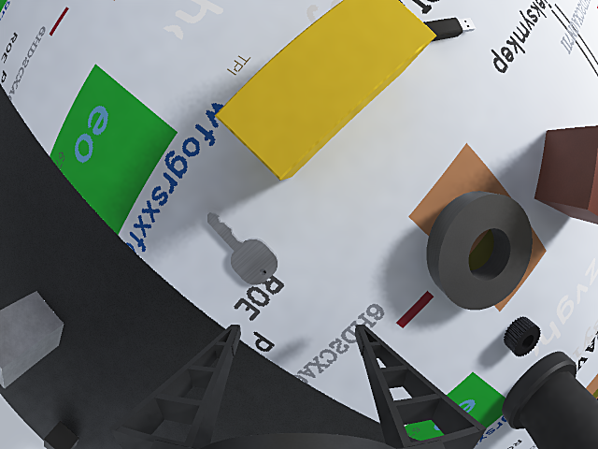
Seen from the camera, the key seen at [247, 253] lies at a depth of 16.1 centimetres.
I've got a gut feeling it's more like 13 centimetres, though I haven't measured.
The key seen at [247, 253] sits 16.1 centimetres from the camera.
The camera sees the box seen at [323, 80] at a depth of 9.3 centimetres.
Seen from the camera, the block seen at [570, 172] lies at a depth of 11.3 centimetres.
